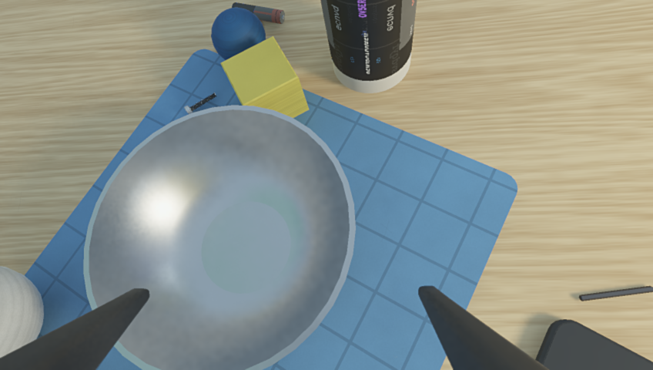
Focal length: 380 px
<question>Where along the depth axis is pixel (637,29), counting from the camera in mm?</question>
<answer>268</answer>
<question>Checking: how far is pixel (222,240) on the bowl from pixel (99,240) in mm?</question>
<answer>69</answer>
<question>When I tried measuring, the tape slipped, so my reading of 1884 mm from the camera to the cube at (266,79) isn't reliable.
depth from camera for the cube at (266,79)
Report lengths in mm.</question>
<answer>245</answer>
